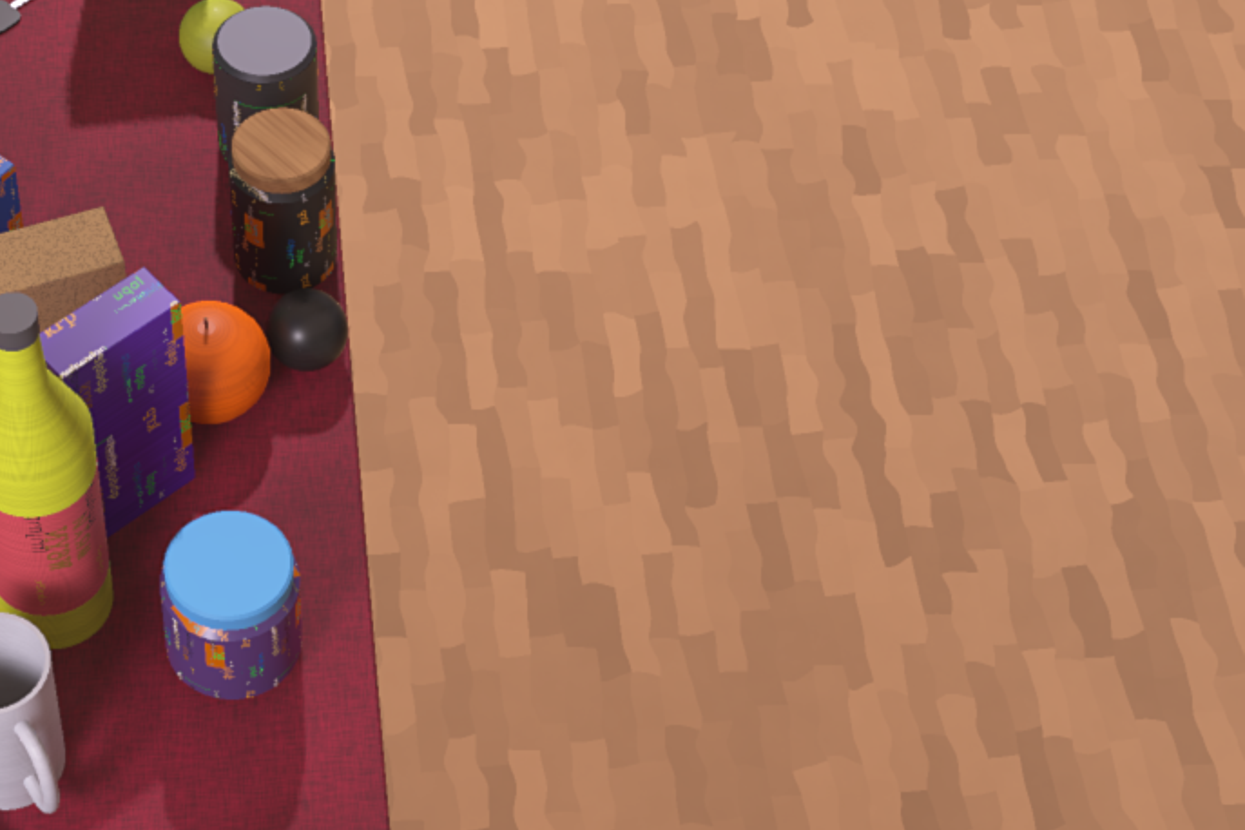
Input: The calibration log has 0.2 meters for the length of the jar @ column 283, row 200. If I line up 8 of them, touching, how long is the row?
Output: 1.6 meters
